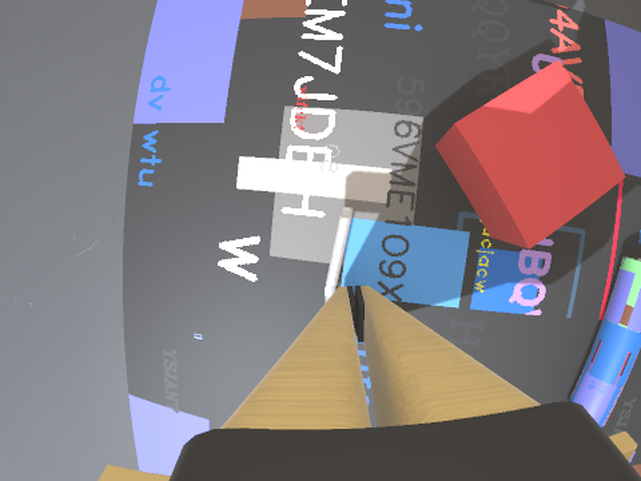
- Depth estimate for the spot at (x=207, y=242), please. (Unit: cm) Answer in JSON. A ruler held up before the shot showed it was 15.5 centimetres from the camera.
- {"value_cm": 15.5}
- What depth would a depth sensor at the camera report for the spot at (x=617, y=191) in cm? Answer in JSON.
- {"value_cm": 12.5}
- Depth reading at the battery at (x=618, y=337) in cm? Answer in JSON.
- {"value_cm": 11.3}
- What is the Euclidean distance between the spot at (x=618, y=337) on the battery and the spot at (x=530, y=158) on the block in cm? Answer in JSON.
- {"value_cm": 8.6}
